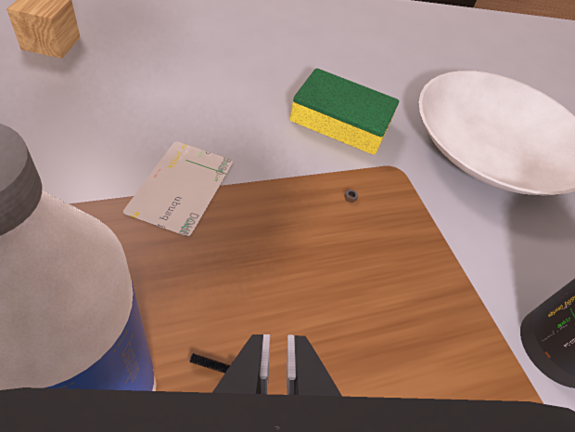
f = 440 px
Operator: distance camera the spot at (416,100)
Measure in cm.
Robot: ~46.7 centimeters
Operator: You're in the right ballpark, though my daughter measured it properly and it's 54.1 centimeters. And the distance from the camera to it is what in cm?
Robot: 54.1 centimeters
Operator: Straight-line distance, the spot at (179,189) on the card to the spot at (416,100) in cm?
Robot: ~31.6 centimeters
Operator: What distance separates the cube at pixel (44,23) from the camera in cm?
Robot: ~45.8 centimeters
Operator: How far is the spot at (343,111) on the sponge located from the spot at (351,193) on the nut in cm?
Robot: ~9.1 centimeters
